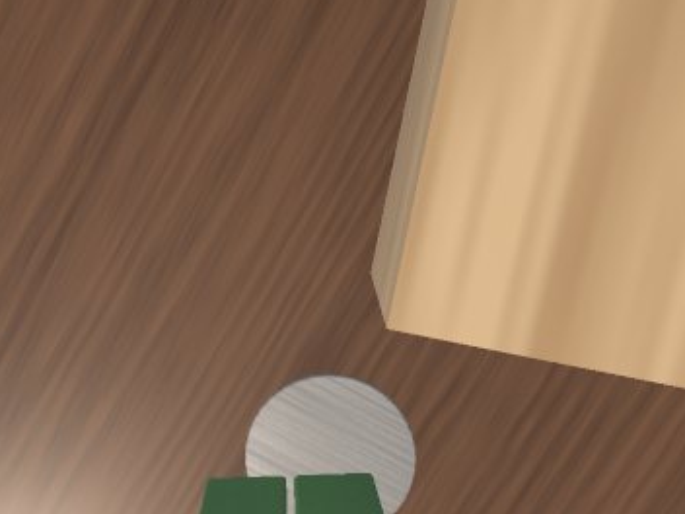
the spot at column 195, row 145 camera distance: 11 cm
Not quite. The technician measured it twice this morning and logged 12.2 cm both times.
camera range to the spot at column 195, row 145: 12.2 cm
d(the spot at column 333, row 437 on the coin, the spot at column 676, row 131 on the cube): 7.7 cm
